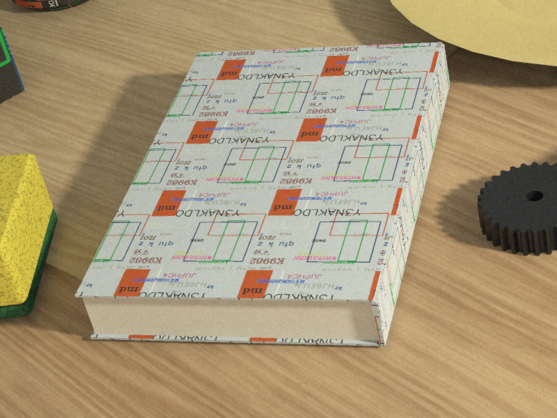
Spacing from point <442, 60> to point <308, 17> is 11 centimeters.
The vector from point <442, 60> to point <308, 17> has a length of 11 centimeters.
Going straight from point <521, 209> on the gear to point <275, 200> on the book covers 9 centimeters.
